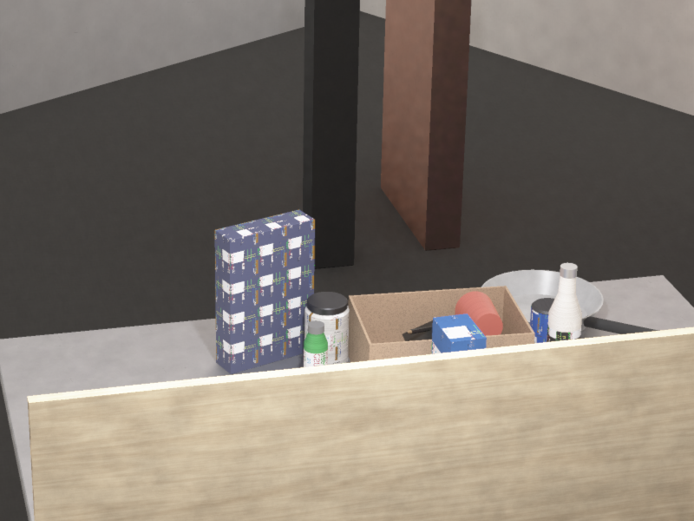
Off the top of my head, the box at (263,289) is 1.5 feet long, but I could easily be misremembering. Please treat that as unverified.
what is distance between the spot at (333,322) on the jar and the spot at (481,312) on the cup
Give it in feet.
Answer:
0.9 feet
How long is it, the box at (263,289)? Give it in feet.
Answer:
I'd say 0.9 feet.
